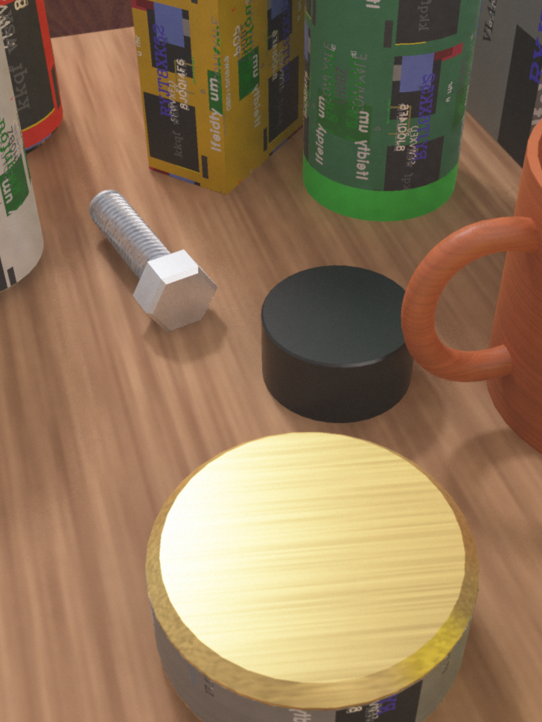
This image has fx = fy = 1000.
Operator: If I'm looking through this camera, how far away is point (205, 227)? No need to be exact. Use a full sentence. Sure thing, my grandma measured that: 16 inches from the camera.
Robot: The camera sees point (205, 227) at a depth of 16 inches.
